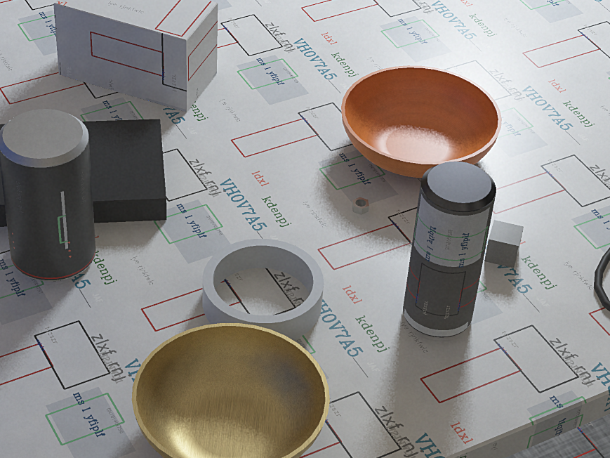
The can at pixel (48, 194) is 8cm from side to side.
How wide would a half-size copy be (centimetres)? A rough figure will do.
4
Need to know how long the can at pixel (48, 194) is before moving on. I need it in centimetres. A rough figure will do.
16
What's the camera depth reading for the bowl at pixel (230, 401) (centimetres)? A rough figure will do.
129
